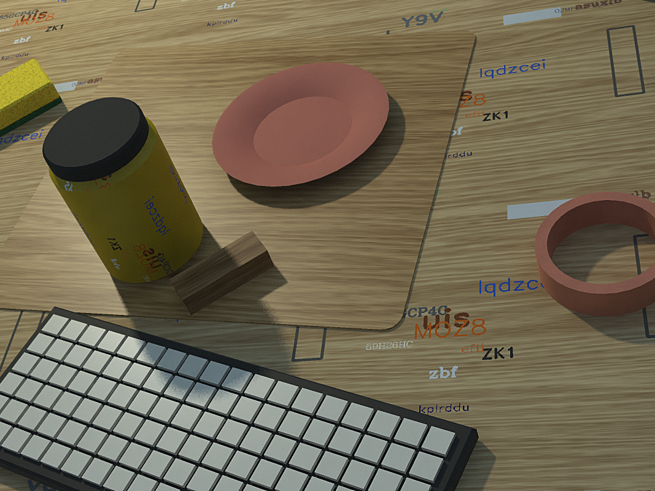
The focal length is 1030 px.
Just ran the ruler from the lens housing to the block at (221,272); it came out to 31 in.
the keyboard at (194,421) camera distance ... 27.7 in.
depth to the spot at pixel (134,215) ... 30.3 in.
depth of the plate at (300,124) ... 35.8 in.
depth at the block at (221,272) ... 31 in.
